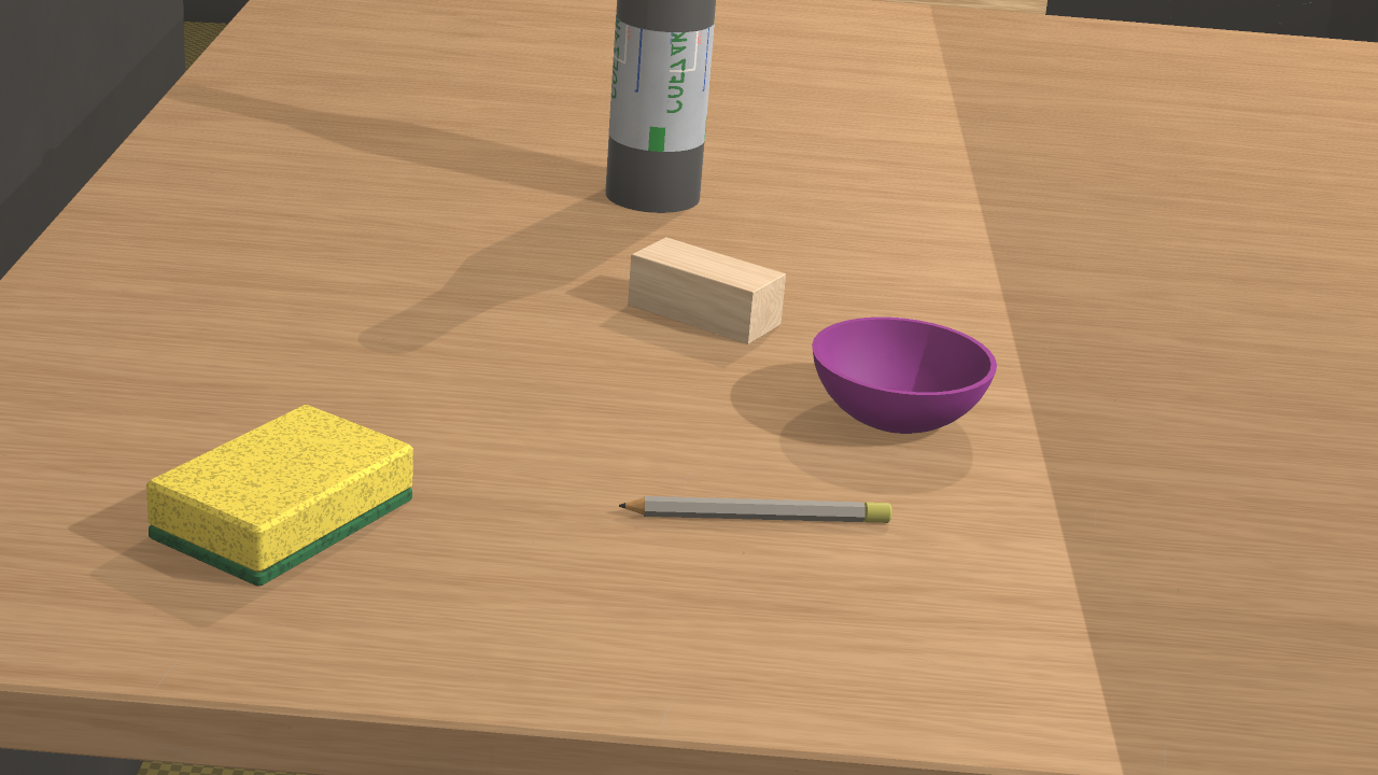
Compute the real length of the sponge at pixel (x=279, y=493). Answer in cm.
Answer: 11
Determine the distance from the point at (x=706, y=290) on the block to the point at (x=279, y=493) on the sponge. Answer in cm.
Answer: 32
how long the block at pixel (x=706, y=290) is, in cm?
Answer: 9
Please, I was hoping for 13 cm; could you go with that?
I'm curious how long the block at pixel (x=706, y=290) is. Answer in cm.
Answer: 9
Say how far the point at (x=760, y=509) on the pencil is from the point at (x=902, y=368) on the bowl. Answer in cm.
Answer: 17
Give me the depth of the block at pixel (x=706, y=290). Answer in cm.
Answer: 112
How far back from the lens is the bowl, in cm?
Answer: 108
